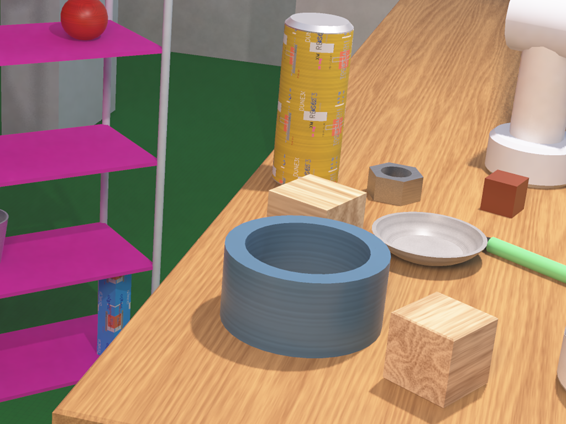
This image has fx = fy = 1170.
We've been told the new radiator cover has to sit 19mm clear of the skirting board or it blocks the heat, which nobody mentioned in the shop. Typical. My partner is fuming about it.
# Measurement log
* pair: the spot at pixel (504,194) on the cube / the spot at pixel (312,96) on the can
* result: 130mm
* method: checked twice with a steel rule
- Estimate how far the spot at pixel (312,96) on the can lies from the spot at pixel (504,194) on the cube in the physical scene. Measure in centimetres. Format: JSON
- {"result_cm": 13}
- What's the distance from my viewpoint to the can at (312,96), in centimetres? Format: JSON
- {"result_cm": 69.3}
